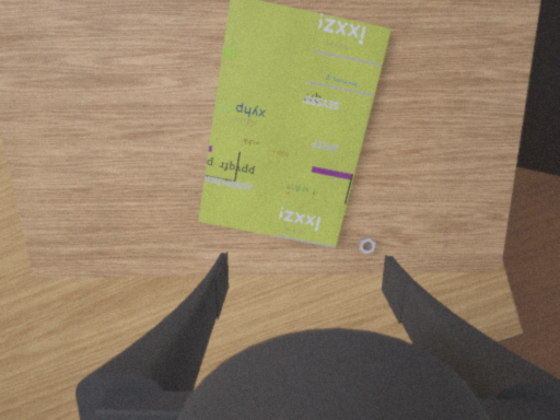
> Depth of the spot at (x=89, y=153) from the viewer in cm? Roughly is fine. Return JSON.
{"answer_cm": 37}
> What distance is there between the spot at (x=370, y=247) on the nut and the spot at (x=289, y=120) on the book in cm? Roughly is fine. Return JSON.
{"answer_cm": 16}
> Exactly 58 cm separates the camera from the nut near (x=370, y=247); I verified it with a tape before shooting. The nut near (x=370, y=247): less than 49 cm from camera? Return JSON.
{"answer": false}
